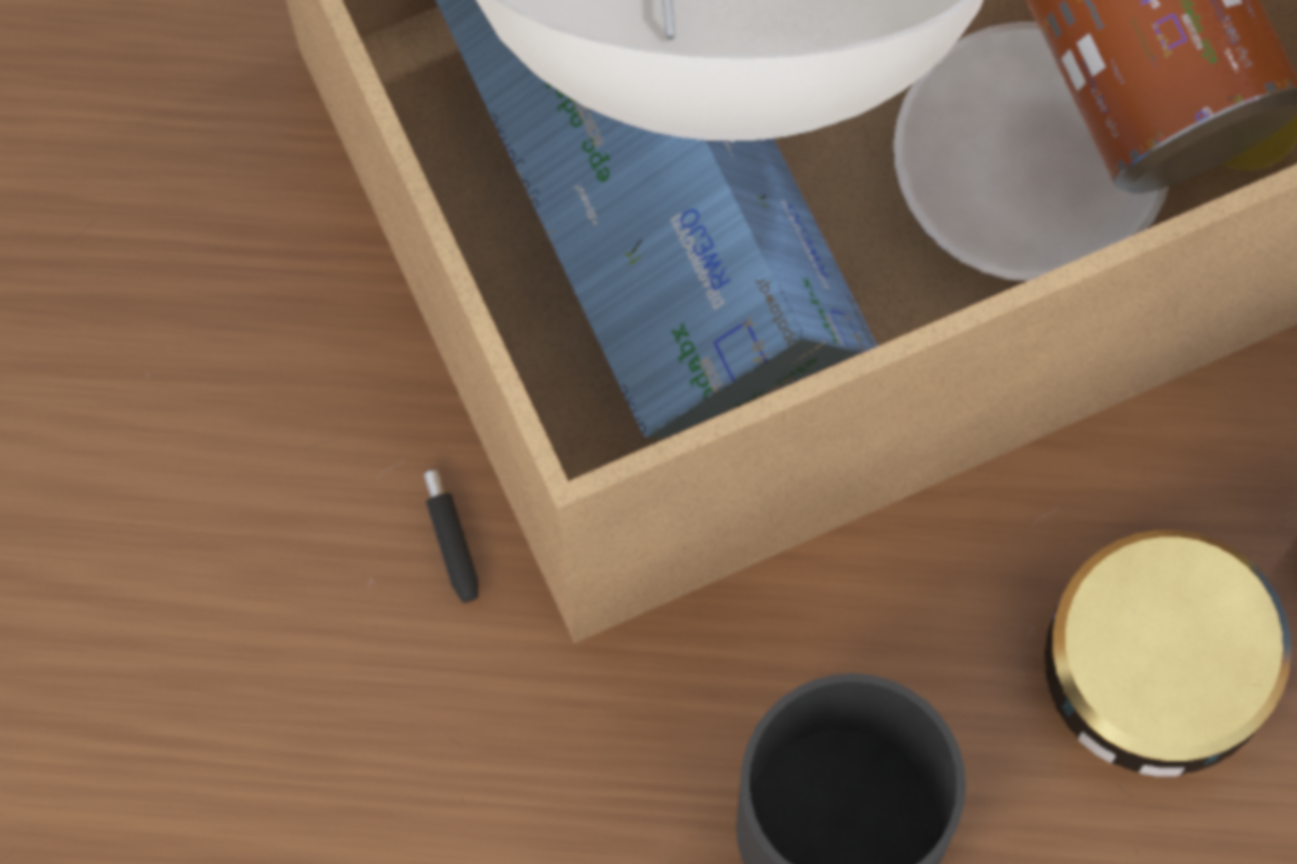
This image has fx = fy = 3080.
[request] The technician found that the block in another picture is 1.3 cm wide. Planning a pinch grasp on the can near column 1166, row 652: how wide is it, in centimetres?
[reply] 8.4 cm
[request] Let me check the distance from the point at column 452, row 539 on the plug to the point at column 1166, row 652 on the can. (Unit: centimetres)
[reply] 26.2 cm
